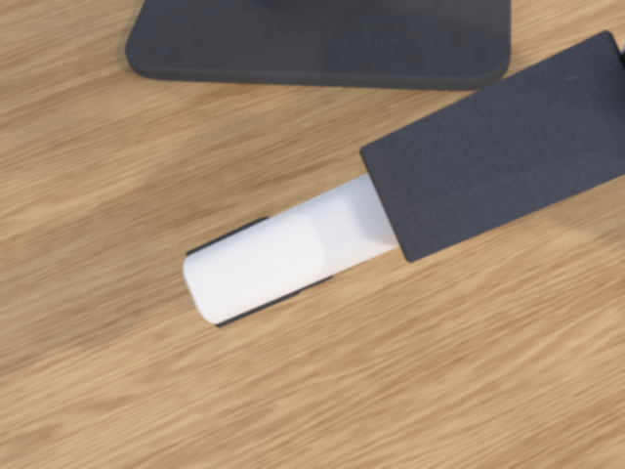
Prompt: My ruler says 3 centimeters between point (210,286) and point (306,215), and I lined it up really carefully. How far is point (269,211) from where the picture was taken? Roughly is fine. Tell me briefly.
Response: The z-distance from the camera to point (269,211) is 34 centimeters.

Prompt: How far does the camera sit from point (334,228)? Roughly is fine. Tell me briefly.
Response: In camera coordinates, point (334,228) has a depth of 18 centimeters.

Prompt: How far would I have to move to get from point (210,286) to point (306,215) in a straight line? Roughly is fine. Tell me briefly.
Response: Measured in 3D, the distance from point (210,286) to point (306,215) is 3 centimeters.

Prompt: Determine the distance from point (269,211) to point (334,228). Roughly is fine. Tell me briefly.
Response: The vector from point (269,211) to point (334,228) has a length of 16 centimeters.

